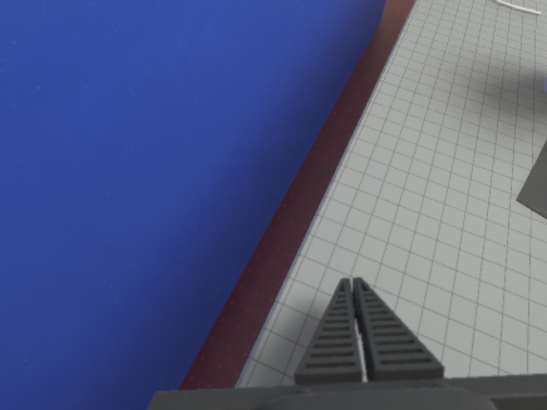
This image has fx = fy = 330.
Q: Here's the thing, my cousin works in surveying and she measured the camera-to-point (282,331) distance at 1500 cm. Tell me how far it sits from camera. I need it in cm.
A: About 15.1 cm, going by the photo. Is 1500 cm a typo?
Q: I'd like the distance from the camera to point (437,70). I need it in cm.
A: 23.3 cm
